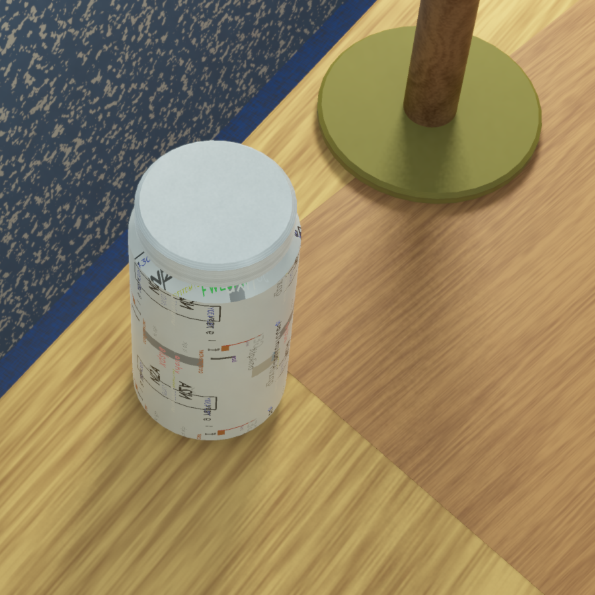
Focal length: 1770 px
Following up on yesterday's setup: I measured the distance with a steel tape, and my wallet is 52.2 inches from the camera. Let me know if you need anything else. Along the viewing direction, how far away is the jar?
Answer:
26.7 inches
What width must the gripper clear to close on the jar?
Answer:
2.6 inches
